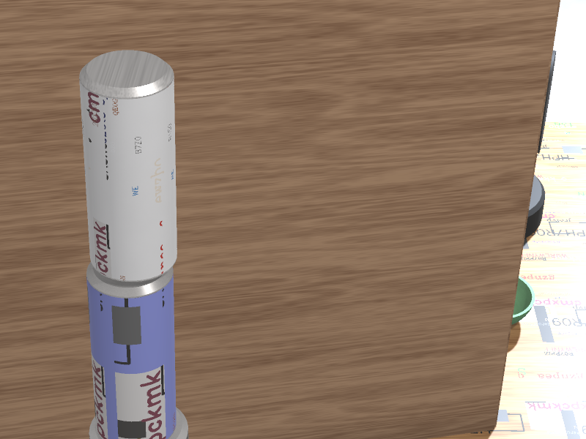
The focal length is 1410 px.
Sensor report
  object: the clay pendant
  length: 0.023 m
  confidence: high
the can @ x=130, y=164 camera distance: 0.8 m
